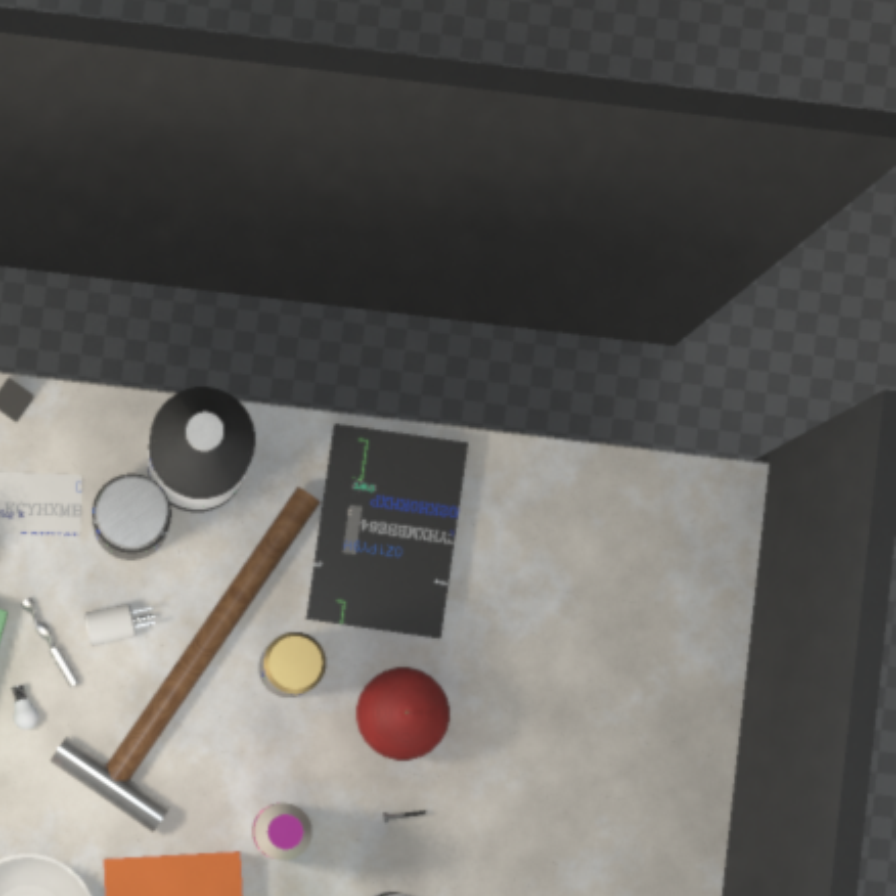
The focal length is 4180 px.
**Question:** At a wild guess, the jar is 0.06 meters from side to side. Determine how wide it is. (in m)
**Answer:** 0.07

